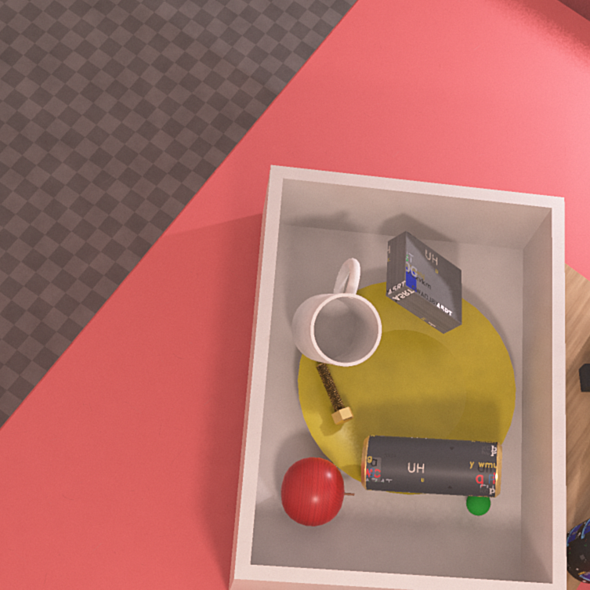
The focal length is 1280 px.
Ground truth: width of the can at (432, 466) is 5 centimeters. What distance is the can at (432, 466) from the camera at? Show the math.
Real span ≈ 5.0 cm, as given
Opposite edges: (430, 493), (433, 439)
Span in the image = √((433 - 430)² + (493 - 439)²) = 54 px
Depth = focal length · real span / span in the image = 1280 · 5.0 / 54 = 118.5 cm
